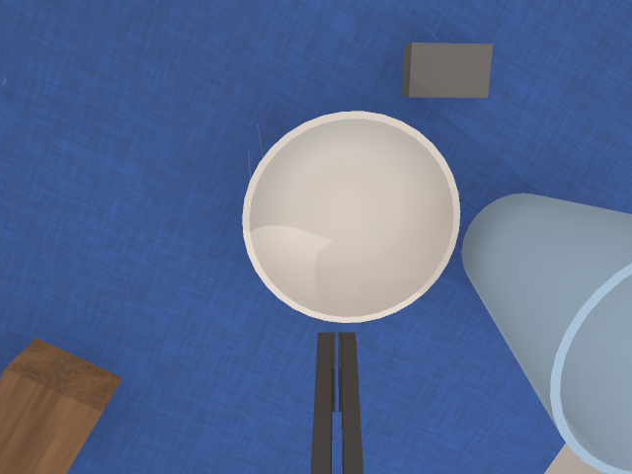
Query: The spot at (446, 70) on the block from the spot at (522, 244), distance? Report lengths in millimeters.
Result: Just about 81 mm.
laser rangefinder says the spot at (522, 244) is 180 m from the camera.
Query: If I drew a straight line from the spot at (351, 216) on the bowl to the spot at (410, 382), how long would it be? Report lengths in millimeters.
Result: They're about 104 mm apart.
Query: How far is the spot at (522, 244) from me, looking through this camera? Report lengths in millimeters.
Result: Roughly 182 mm. The 180 m figure must have the wrong number or unit.
